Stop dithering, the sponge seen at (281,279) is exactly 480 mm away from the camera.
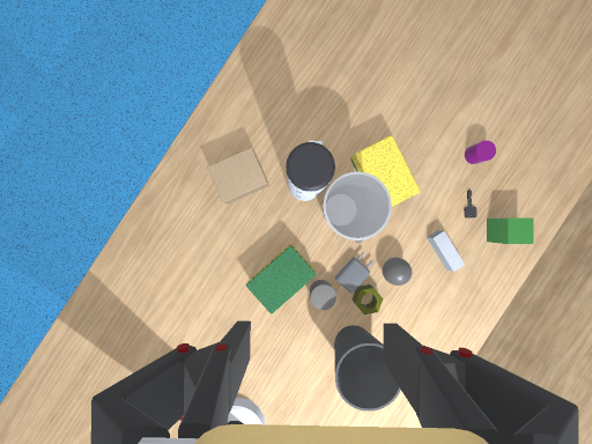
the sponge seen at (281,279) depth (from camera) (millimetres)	480
